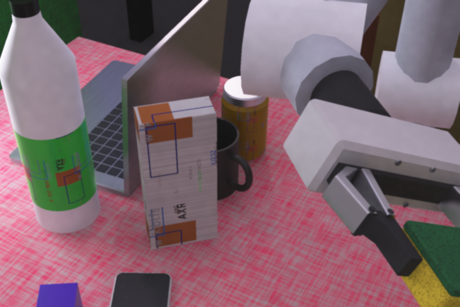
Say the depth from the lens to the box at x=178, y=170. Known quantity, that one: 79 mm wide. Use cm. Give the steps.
Real size: about 7.9 cm, as given
Edge pixels: (141, 177), (217, 169)
Size in pixels = sqrt((217 - 141)^2 + (177 - 169)^2) = 76 px
Focal length: about 650 px
Distance = focal length * real size / size in pixels = 650 * 7.9 / 76 = 67.6 cm
